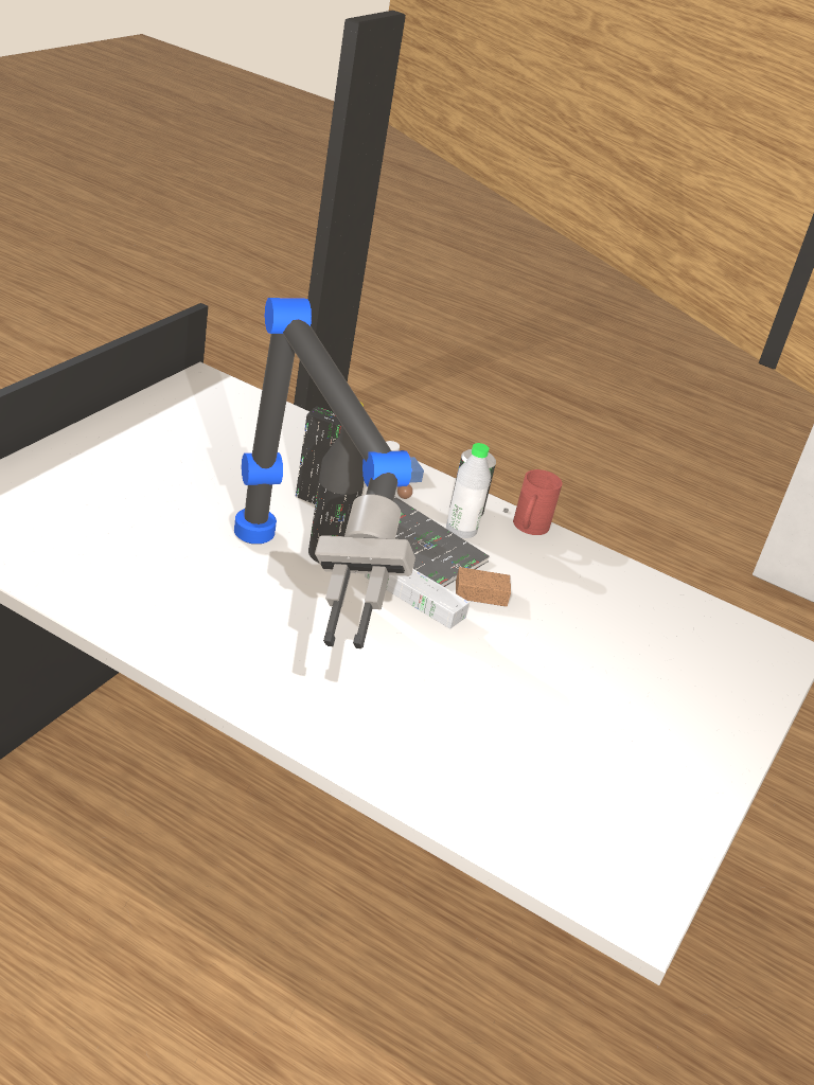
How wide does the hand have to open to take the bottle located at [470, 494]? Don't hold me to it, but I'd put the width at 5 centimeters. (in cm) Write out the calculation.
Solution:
Distance from the camera ≈ 223.8 cm
Edge pixels: (454, 486), (485, 494)
Span in the image = √((485 - 454)² + (494 - 486)²) = 32 px
Focal length ≈ 1230 px
Actual span = distance from the camera · span in the image / focal length = 223.8 · 32 / 1230 = 5.8 cm
